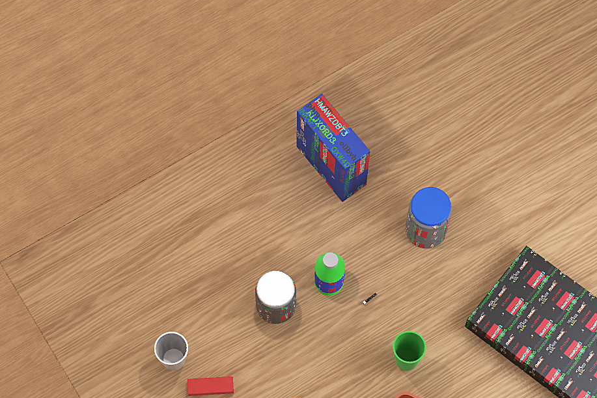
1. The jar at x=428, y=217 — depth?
365cm
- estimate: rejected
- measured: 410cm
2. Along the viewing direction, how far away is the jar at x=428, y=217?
410cm
